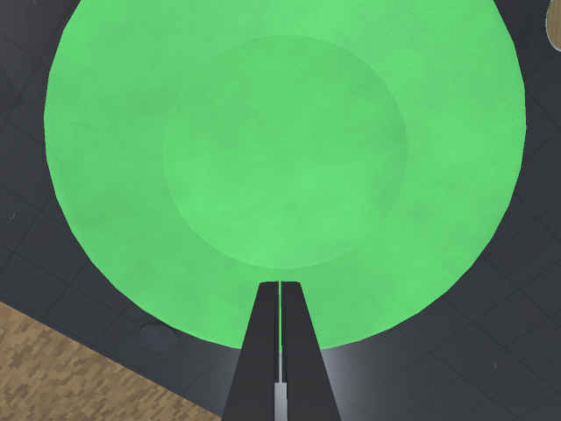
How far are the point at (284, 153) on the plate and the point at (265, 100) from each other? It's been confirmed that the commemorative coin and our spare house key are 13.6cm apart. Straight line: 2.8cm.
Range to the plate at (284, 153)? It's roughly 19.7cm from the lens.
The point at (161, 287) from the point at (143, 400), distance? 115.6cm or so.
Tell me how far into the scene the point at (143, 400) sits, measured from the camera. The depth is 117.9cm.
